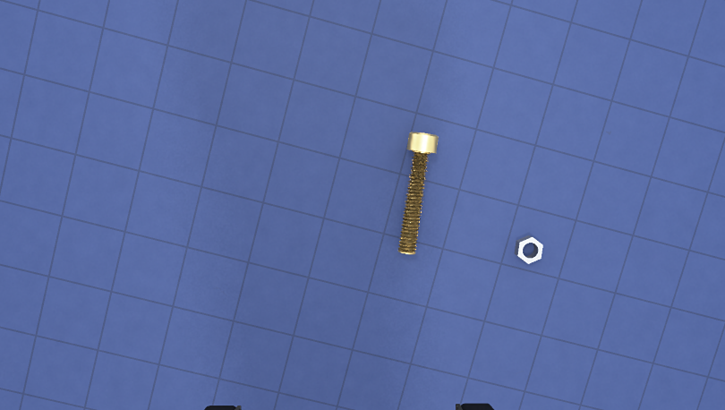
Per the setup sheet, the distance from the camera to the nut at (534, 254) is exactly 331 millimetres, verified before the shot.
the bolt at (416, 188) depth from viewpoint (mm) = 317
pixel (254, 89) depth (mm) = 320
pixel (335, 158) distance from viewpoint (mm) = 325
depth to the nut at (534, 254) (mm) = 331
